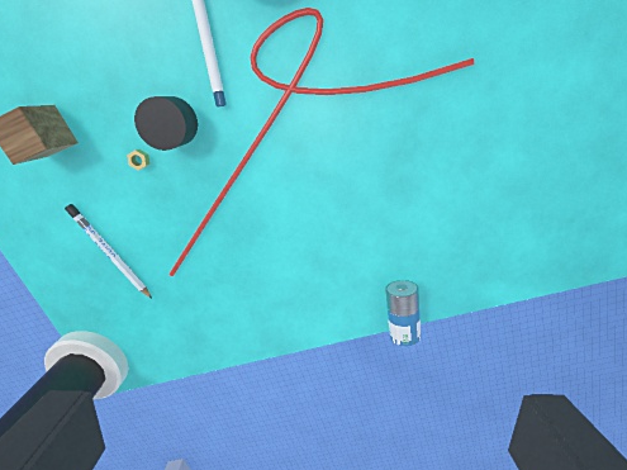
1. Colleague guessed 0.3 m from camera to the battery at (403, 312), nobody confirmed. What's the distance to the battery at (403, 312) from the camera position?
~0.353 m.
